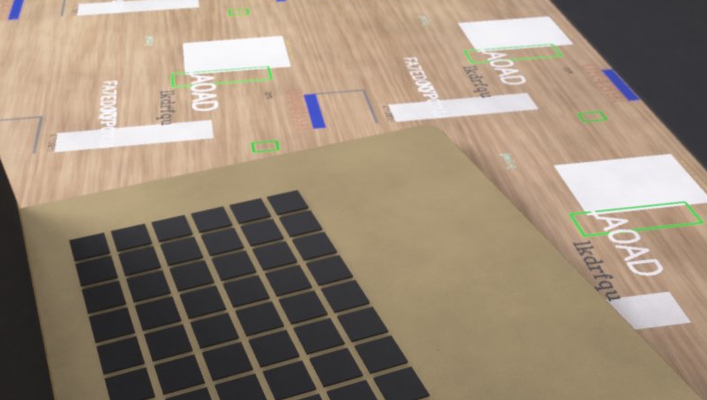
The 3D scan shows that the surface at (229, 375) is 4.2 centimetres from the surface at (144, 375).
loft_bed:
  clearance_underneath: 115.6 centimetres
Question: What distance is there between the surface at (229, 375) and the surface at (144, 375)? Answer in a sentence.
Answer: I'll go with the given 4.2 centimetres.

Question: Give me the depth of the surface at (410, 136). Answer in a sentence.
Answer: The depth is 66.3 centimetres.

